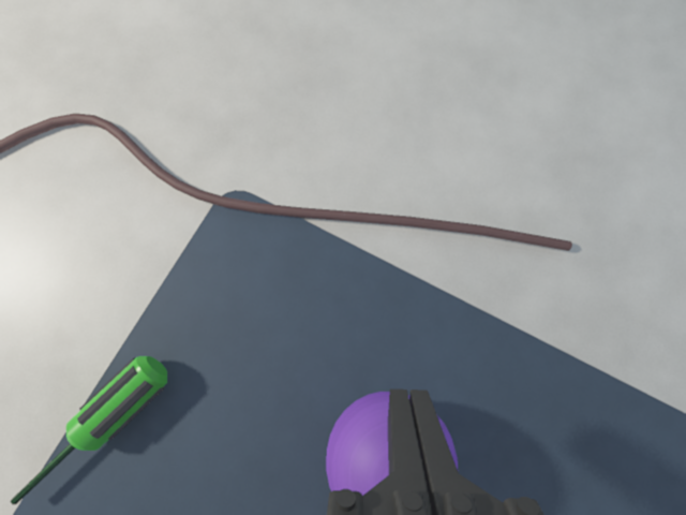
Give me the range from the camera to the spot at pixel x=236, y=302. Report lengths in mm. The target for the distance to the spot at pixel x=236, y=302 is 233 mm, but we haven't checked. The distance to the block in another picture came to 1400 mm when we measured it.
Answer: 206 mm
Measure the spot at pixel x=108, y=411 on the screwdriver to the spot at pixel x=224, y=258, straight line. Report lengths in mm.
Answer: 91 mm
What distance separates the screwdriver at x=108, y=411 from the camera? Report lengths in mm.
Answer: 173 mm
